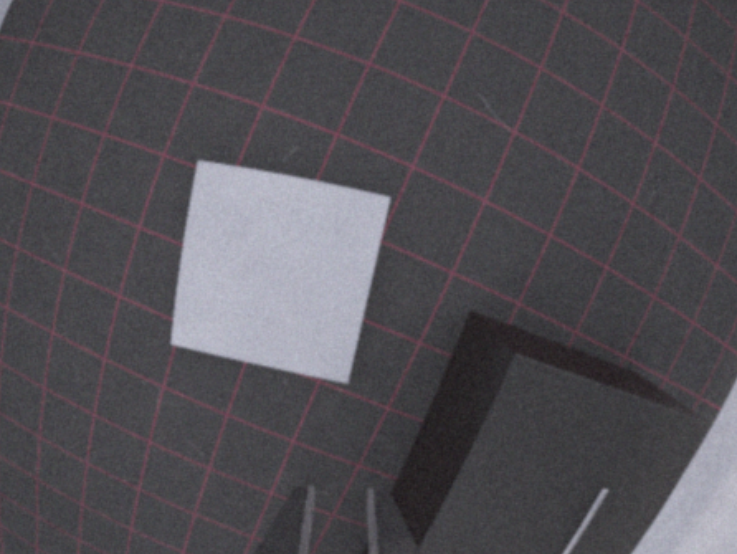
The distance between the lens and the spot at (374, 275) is 23.8 centimeters.
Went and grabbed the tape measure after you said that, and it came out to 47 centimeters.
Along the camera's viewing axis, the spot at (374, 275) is 47 centimeters out.
